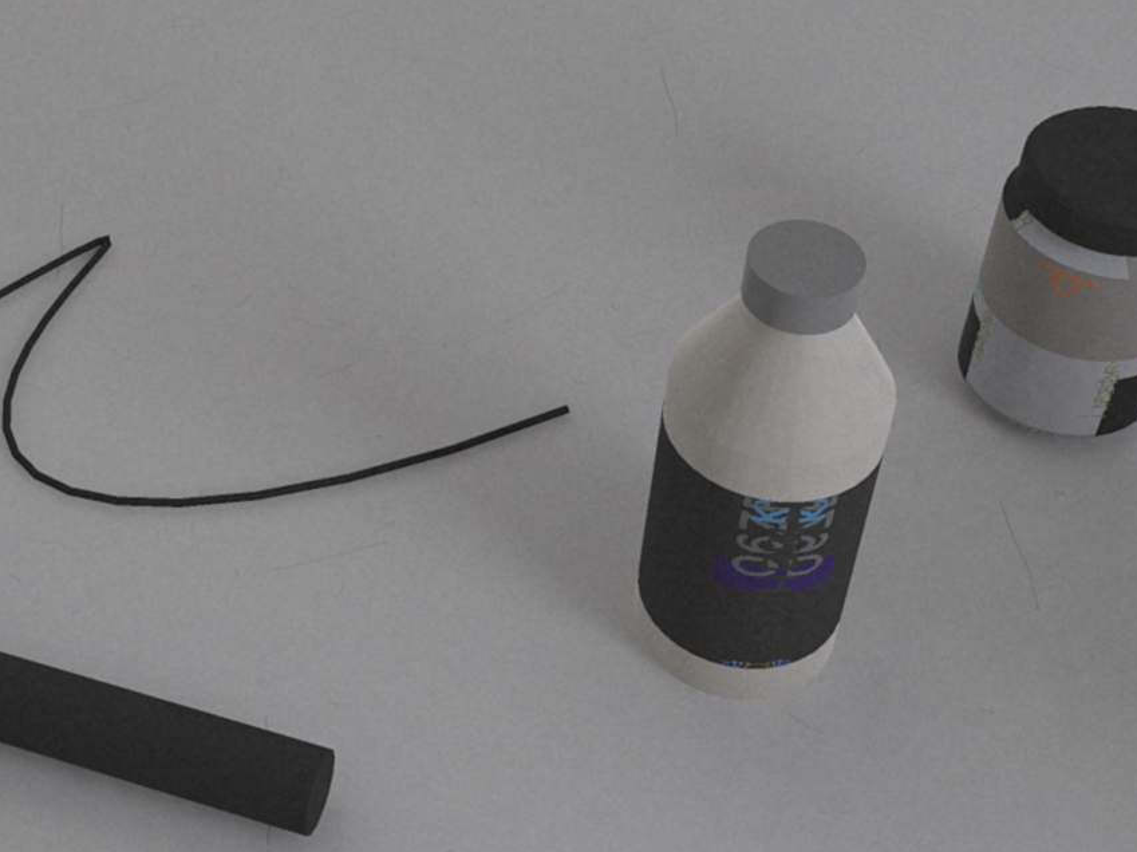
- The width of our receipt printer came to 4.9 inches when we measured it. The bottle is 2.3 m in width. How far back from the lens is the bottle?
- That's 21.3 inches.
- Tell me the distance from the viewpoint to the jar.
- 24.8 inches, roughly.
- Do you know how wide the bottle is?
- Roughly 2.3 inches. The 2.3 m figure must have the wrong number or unit.
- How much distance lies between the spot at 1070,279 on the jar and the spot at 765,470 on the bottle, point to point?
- 6.1 inches or so.
